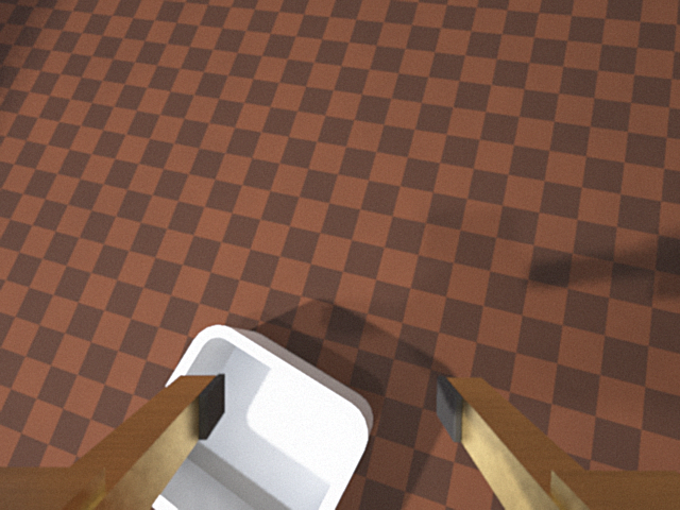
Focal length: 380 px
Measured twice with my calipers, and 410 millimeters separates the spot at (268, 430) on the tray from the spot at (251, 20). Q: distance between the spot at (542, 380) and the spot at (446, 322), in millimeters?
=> 78
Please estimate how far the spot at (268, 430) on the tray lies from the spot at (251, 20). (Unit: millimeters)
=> 410
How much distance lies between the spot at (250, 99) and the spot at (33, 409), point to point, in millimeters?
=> 344
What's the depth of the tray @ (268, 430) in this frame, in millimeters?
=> 290
